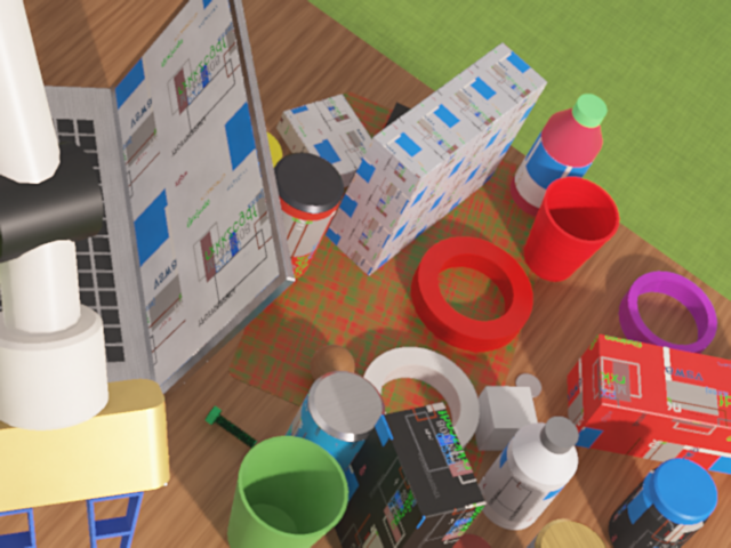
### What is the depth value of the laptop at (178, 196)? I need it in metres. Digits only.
1.64

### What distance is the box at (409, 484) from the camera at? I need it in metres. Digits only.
1.46

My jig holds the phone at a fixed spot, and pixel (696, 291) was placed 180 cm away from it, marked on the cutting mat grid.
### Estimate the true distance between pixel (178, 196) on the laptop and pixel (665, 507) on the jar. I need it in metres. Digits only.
0.49

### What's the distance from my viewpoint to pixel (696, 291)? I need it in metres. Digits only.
1.8

